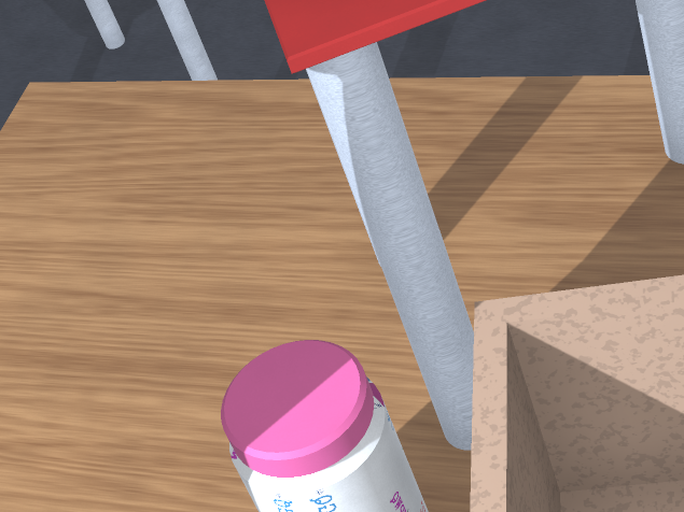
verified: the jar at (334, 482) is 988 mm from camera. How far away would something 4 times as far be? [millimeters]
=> 3952 mm
